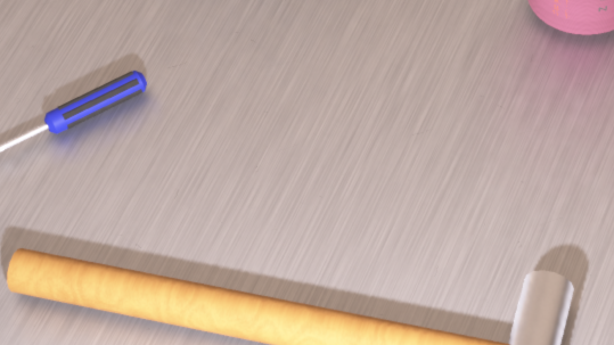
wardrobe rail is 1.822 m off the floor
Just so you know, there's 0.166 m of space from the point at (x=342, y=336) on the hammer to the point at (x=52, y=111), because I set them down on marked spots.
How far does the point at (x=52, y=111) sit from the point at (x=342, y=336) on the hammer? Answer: 0.166 m
